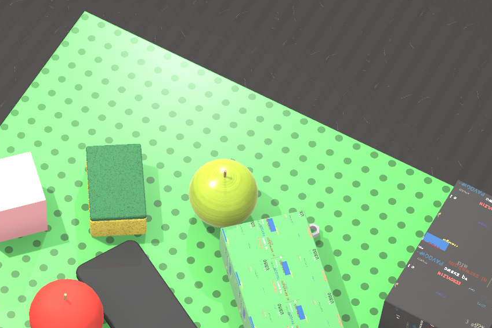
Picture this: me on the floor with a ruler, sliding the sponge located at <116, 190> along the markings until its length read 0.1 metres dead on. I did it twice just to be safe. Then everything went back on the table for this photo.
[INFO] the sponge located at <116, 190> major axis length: 0.1 metres
